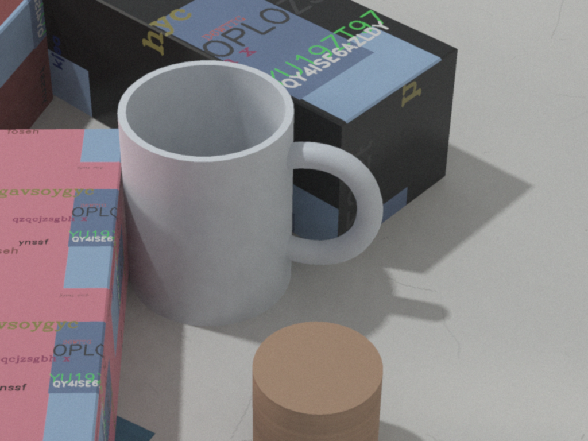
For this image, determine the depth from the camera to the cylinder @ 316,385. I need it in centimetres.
50.2 cm

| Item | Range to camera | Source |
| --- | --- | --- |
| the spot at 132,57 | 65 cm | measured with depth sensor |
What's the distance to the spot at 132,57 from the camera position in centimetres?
65 cm

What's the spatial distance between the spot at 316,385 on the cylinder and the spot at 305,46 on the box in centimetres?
17.3 cm

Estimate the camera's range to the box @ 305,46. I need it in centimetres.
62 cm

